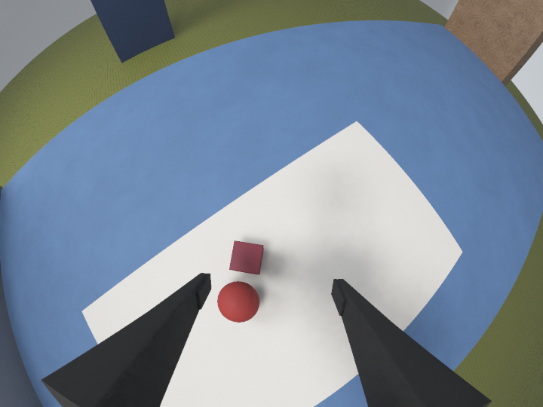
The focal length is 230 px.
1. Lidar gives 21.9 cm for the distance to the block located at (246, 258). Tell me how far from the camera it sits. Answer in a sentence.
It's 21.9 cm away.
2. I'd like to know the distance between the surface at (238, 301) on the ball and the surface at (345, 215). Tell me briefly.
Straight line: 16 cm.
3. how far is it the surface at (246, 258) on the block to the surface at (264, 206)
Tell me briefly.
Straight line: 7.3 cm.
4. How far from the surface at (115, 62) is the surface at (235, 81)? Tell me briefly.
191.3 cm
